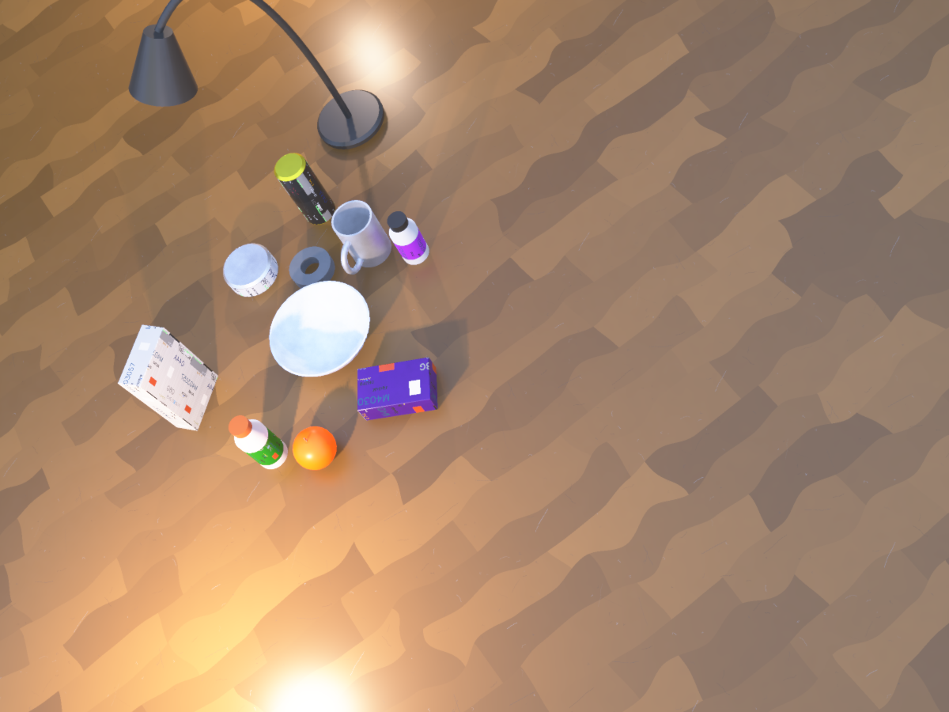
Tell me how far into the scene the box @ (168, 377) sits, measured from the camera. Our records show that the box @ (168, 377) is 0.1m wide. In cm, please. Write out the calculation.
Real span ≈ 10.0 cm (given)
Edges: (149, 405), (189, 350)
Span in the image = √((189 − 149)² + (405 − 350)²) = 68 px
Focal length ≈ 1050 px
Distance = focal length × real span ÷ span in the image = 1050 × 10.0 ÷ 68 = 154.4 cm
